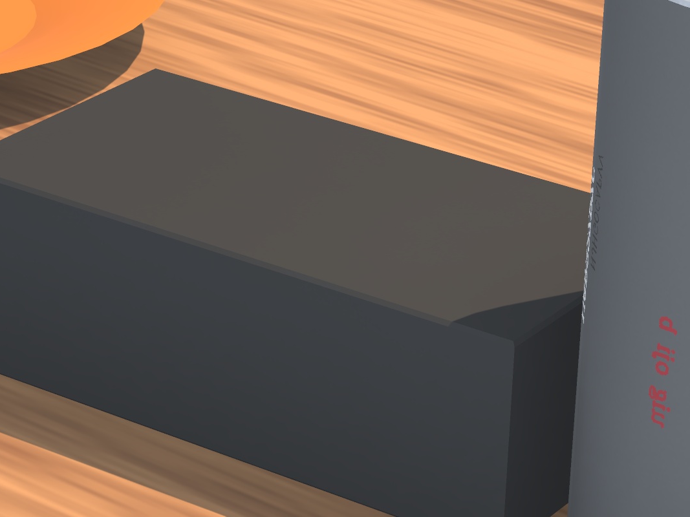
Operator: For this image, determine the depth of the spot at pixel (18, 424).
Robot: 61.3 centimetres from the camera.
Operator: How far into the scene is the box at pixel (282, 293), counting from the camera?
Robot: It's 58 centimetres away.
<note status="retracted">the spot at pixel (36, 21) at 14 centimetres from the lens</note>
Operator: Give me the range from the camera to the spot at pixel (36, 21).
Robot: Approximately 80.9 centimetres.
